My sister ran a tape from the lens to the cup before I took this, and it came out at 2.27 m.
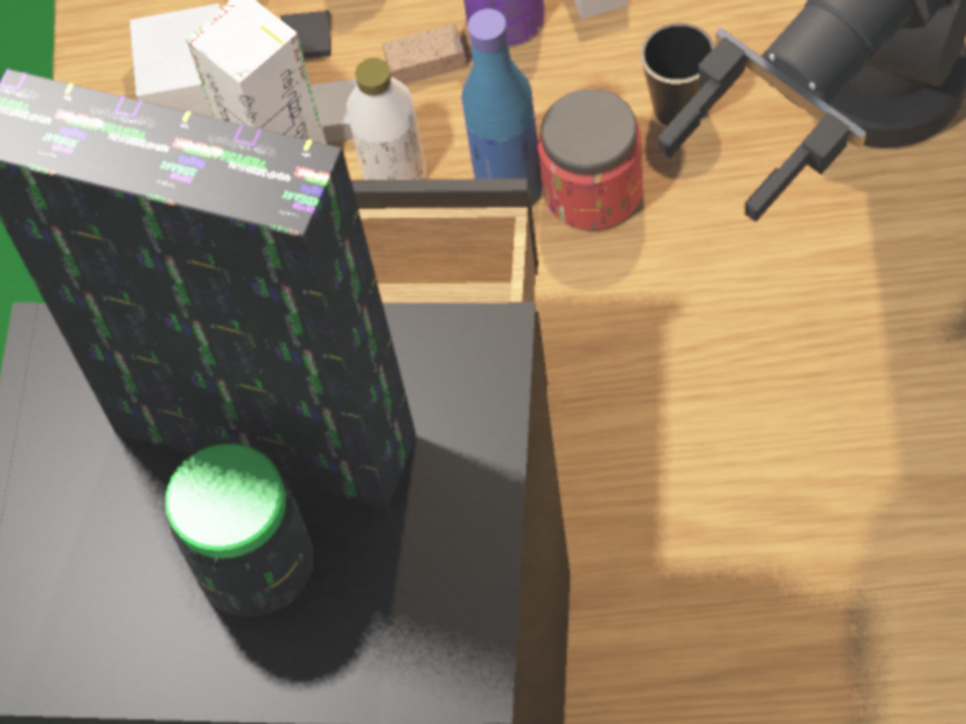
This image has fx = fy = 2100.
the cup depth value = 2.27 m
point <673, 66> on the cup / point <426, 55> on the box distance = 0.27 m
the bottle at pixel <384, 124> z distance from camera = 2.17 m
